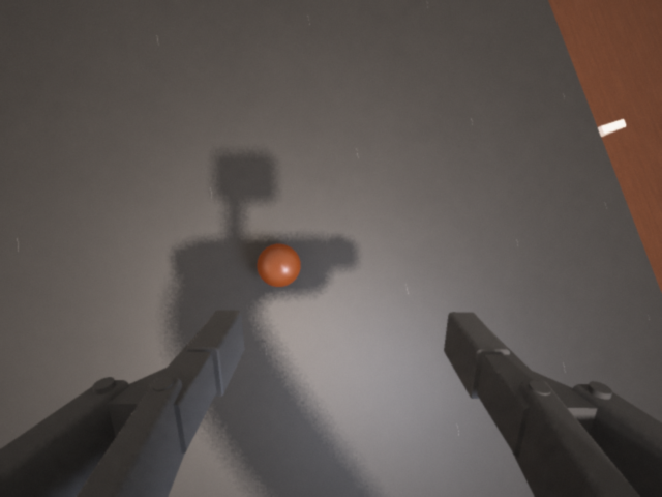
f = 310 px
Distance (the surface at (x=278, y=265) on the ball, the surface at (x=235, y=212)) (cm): 8.4
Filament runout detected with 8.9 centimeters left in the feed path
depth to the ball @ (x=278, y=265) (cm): 28.4
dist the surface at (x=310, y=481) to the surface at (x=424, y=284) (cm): 24.1
